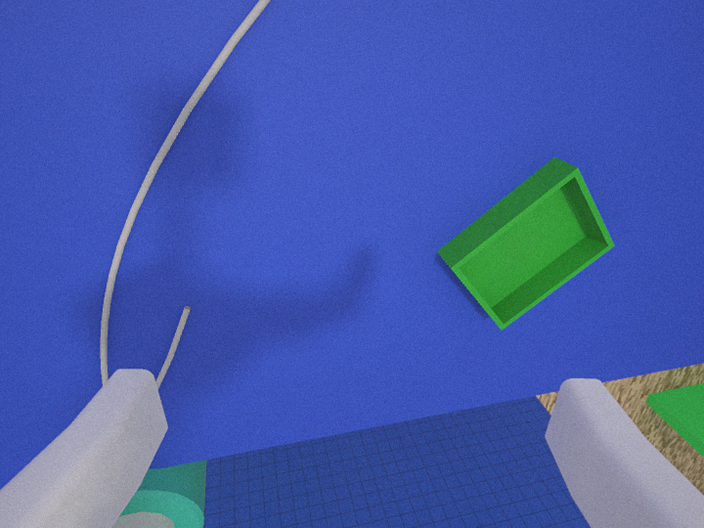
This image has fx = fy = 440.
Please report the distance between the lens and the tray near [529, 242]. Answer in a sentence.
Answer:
That's 30cm.
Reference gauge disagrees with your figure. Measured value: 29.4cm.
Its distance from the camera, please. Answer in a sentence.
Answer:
I'll go with the given 29.4cm.
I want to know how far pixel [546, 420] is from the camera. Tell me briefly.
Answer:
73.2cm.
